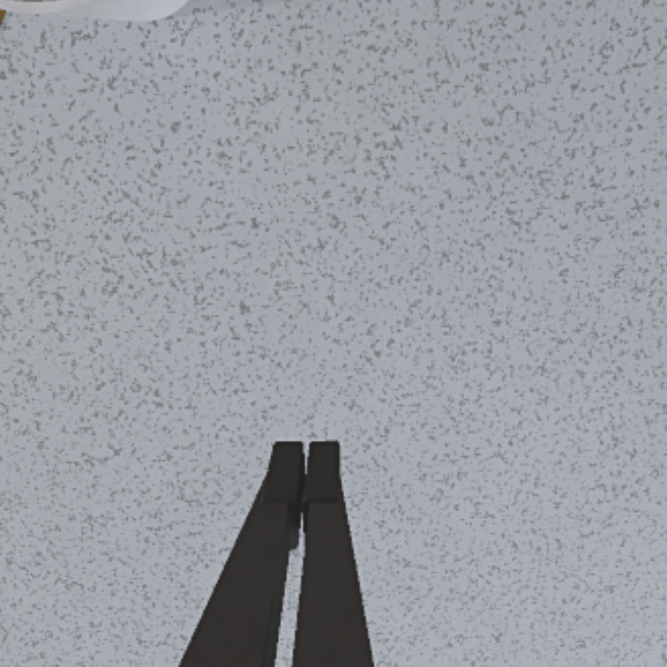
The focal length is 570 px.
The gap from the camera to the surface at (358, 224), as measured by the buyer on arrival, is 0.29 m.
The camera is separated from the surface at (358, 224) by 0.29 m.
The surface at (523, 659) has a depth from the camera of 0.394 m.
